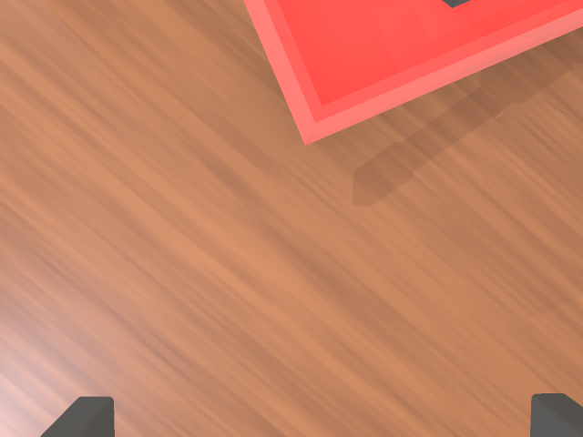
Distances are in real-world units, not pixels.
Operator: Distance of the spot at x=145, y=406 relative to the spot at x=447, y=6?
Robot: Around 220 millimeters, point to point.
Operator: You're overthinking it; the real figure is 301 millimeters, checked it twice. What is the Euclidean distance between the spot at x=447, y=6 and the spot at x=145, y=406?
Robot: The answer is 301 millimeters.
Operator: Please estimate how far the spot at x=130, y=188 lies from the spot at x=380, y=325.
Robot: It comes to 173 millimeters.
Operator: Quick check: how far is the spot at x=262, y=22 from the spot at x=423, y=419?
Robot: 248 millimeters
